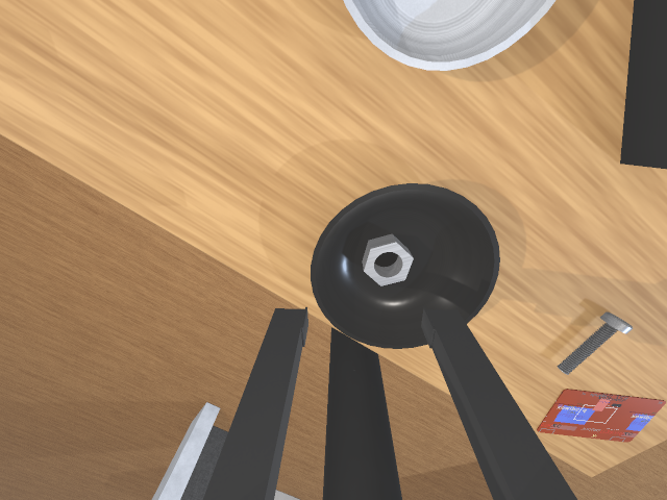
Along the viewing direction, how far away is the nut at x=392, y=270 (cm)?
16.6 centimetres.
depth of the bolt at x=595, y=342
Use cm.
18.5 centimetres.
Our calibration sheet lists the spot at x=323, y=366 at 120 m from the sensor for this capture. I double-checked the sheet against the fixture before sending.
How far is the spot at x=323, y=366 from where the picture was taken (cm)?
That 120 m doesn't fit this picture. I'd estimate 118.1 centimetres.
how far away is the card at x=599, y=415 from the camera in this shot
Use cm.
22.7 centimetres.
